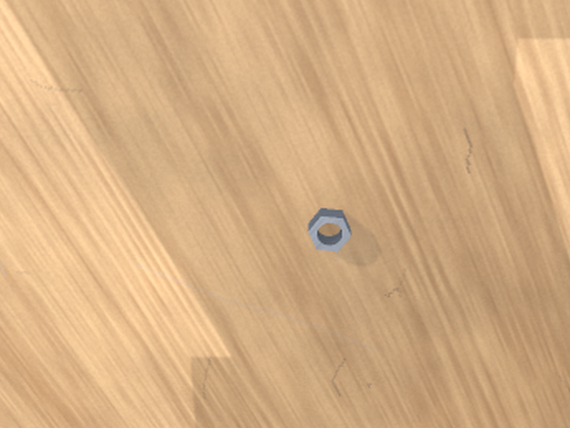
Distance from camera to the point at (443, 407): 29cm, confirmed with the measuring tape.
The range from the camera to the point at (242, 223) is 26cm.
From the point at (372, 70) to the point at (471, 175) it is 4cm.
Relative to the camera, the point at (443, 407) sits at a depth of 29cm.
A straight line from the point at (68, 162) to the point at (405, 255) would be 11cm long.
